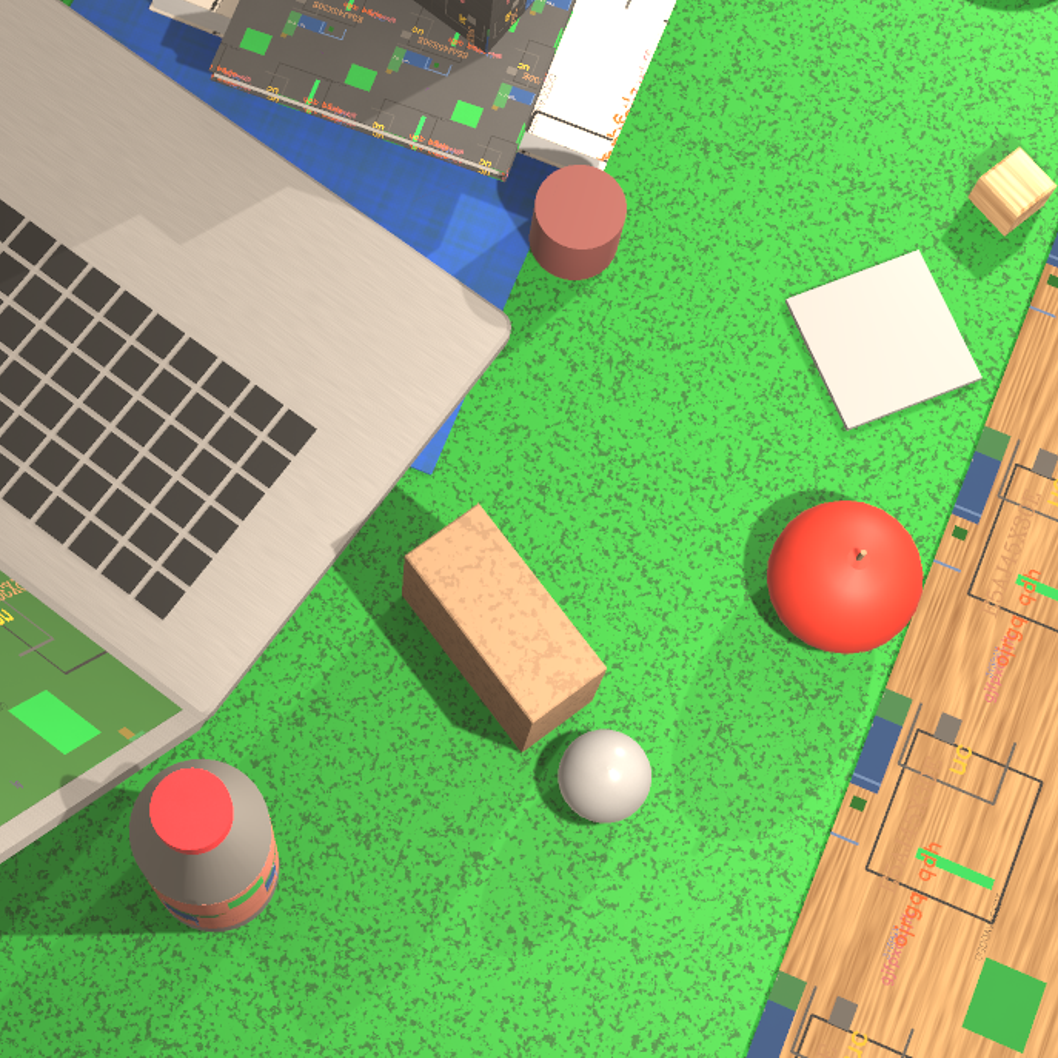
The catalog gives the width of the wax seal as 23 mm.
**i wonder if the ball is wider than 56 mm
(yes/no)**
No

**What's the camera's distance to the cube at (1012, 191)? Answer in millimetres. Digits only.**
1086

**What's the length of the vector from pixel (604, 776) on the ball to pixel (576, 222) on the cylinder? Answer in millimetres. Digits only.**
252

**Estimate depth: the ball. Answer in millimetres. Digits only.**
988

